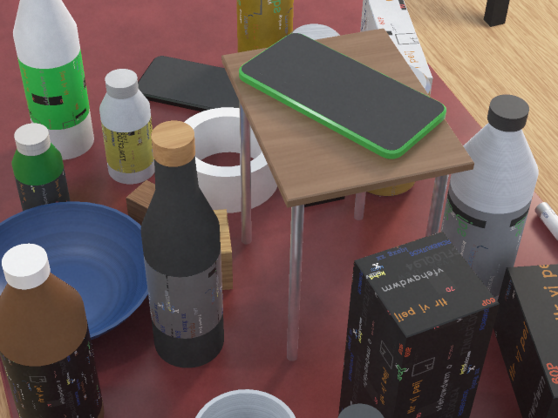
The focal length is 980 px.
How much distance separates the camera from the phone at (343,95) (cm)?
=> 74.7 cm
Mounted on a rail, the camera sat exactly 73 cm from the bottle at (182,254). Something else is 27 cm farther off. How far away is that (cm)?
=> 100 cm
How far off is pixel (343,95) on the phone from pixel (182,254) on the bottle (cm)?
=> 17.2 cm
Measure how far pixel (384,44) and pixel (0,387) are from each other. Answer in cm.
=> 100 cm
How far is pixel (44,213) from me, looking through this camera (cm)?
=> 90.7 cm
